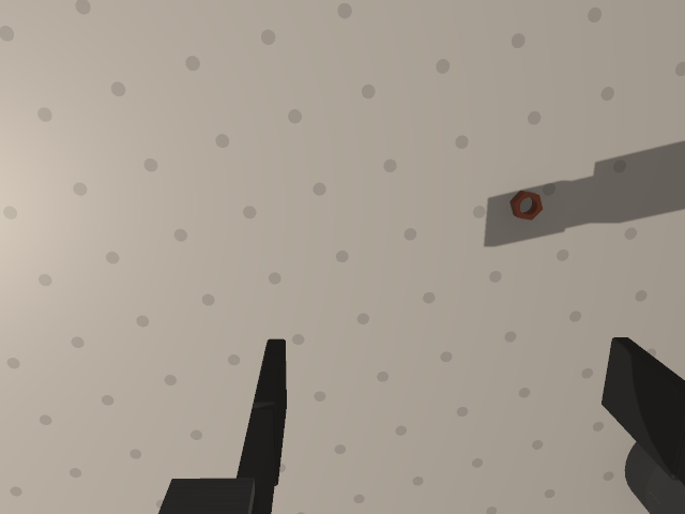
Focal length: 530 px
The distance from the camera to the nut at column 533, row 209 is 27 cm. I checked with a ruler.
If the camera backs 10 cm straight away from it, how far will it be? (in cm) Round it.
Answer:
37
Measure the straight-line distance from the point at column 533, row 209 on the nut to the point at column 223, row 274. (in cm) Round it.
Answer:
16
